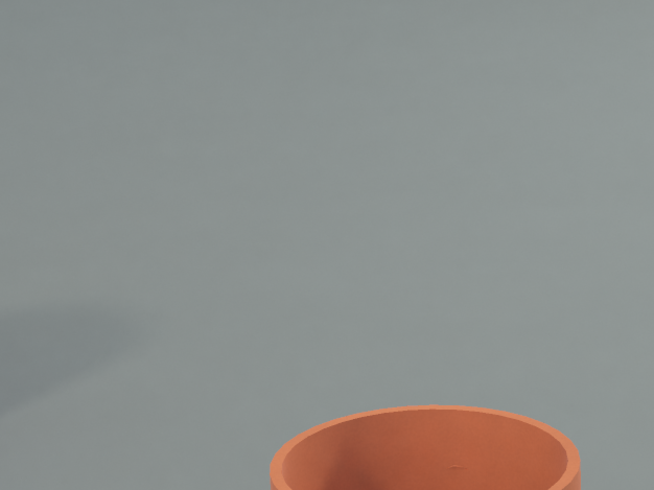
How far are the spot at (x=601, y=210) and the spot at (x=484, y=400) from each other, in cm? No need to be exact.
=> 24 centimetres
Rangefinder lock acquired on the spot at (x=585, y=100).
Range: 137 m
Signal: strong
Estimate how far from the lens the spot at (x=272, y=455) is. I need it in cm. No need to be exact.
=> 94 centimetres
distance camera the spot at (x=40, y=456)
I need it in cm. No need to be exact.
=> 95 centimetres
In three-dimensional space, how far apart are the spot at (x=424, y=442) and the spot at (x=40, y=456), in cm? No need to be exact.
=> 28 centimetres
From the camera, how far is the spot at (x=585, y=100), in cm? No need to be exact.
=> It looks closer to 137 centimetres, so I'd double-check that 137 m.
